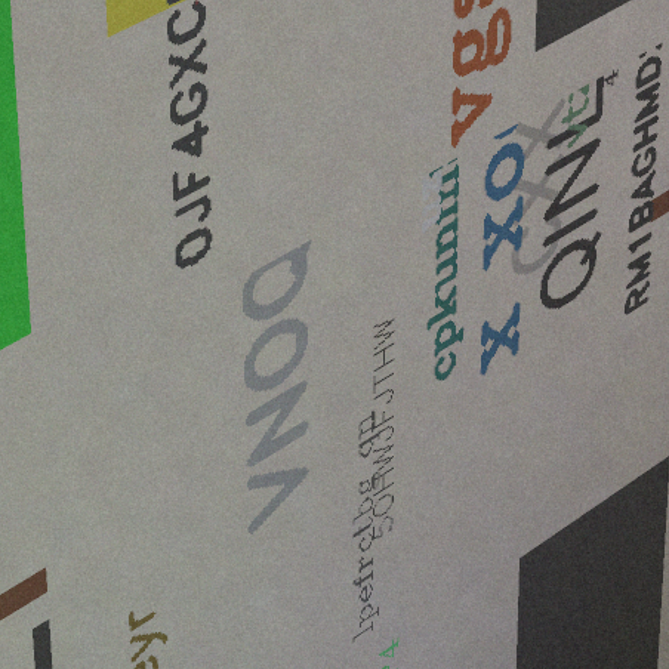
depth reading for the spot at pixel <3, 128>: 31 cm
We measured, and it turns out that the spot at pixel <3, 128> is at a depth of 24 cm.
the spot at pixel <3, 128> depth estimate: 24 cm
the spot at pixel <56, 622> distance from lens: 27 cm
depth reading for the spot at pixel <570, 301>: 30 cm
